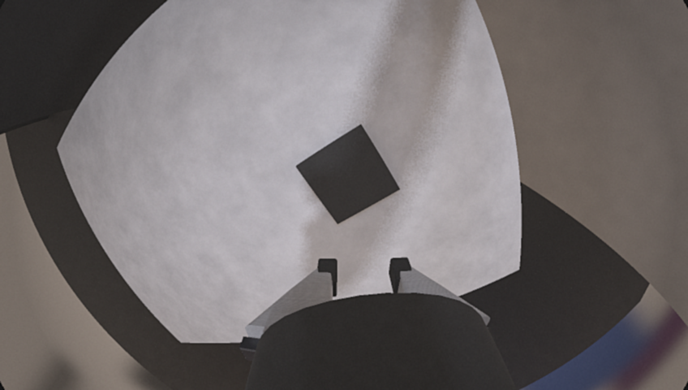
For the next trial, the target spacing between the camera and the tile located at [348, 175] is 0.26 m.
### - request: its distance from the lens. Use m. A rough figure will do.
0.33

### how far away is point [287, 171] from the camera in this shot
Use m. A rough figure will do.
0.34

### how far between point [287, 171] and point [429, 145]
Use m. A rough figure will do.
0.2

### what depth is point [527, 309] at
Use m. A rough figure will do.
1.39

